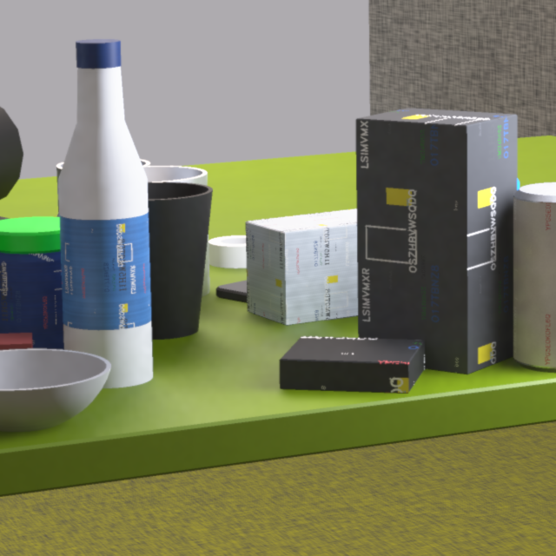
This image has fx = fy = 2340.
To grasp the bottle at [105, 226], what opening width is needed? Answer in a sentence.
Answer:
I'd put it at 0.06 meters.
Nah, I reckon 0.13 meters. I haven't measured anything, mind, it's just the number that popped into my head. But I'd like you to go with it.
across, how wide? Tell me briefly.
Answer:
0.06 meters, roughly.
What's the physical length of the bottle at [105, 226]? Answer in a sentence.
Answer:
It comes to about 0.23 meters.
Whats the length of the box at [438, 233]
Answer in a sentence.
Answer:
I make the box at [438, 233] about 0.18 meters.
